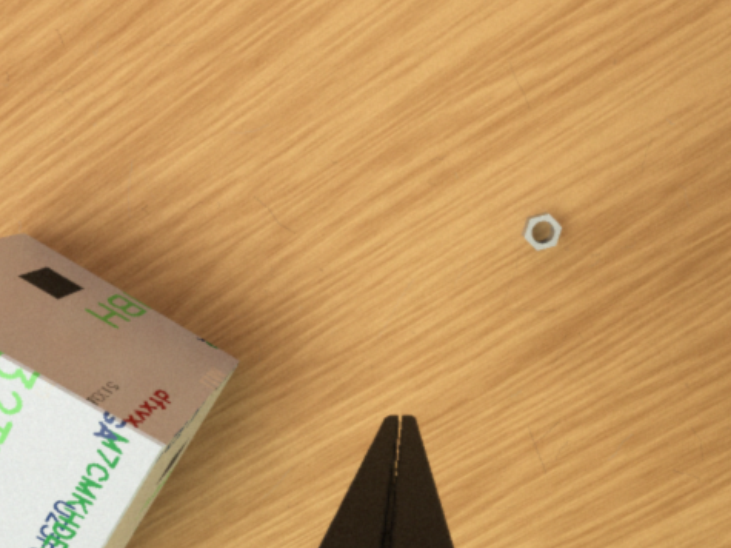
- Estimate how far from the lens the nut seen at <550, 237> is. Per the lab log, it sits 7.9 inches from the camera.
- 7.9 inches
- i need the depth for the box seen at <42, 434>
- 6.7 inches
